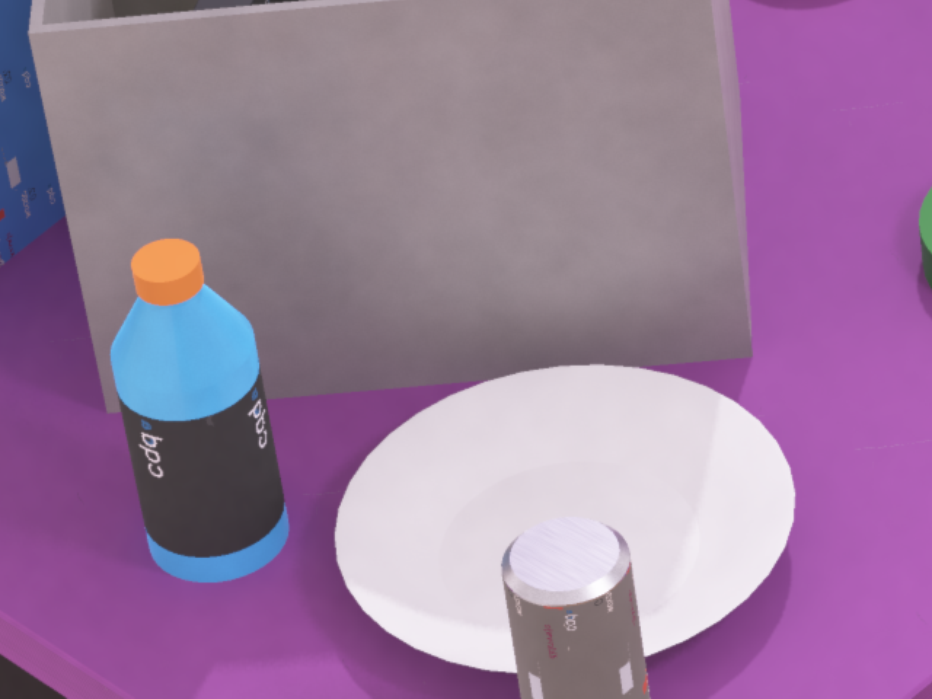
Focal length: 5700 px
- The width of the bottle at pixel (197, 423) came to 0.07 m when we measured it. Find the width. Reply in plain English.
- The span of the bottle at pixel (197, 423) from edge to edge is 0.07 m.
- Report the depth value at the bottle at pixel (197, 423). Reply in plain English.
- The camera is separated from the bottle at pixel (197, 423) by 2.79 m.
